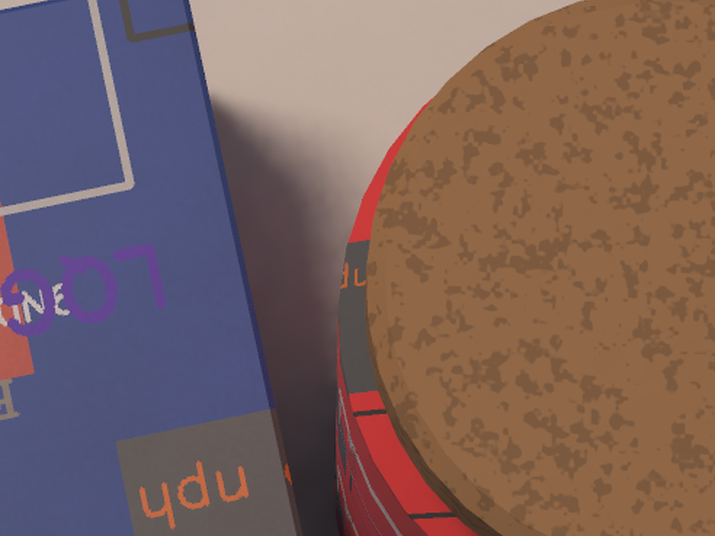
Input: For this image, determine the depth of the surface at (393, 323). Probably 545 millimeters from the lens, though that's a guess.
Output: 390 millimeters.
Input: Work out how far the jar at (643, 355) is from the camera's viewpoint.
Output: 390 millimeters.
